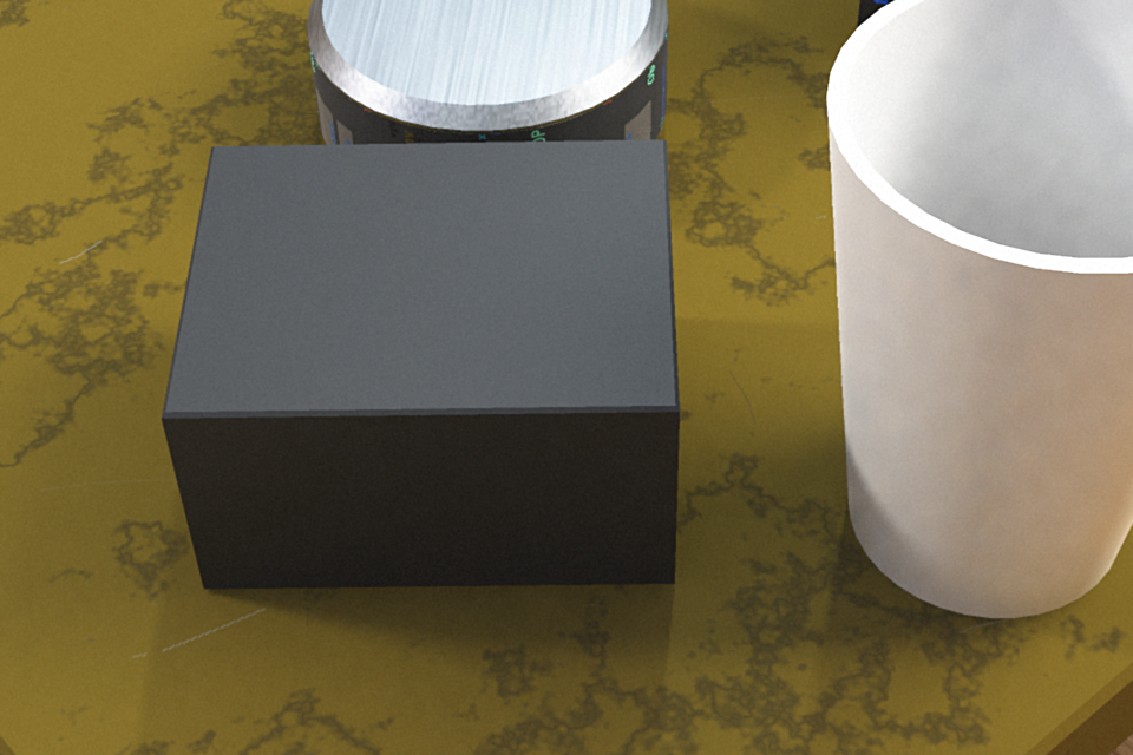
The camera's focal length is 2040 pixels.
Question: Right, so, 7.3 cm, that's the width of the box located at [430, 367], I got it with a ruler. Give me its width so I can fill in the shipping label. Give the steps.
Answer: True size ≈ 7.3 cm (given)
No estimate is needed, so the answer is 7.3 cm.
